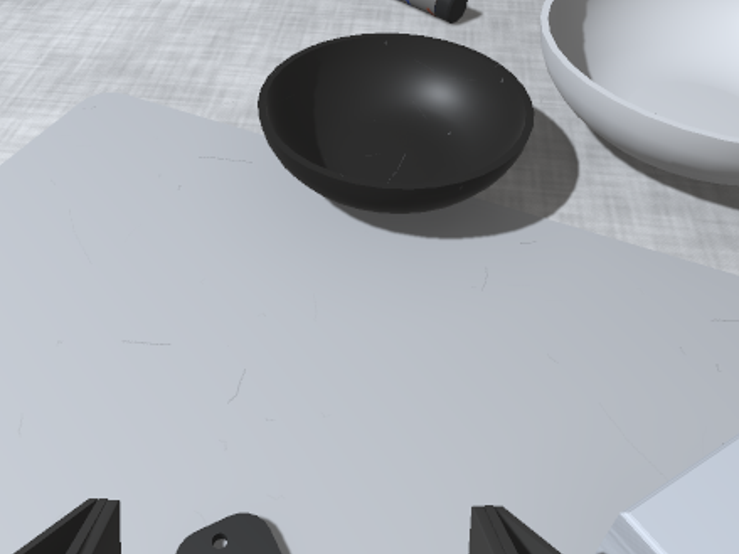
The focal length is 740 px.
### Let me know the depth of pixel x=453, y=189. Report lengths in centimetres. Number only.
24.7

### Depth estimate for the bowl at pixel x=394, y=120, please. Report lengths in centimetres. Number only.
31.4

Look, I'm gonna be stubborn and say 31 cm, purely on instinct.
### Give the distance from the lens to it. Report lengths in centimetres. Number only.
31.4

